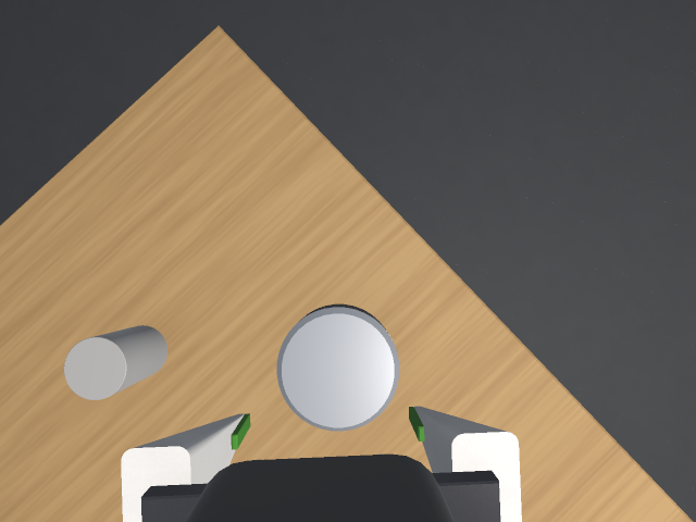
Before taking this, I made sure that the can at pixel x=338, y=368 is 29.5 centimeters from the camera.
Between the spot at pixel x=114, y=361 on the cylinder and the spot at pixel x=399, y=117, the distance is 109.1 centimeters.
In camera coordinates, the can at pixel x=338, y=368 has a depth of 29.5 centimeters.
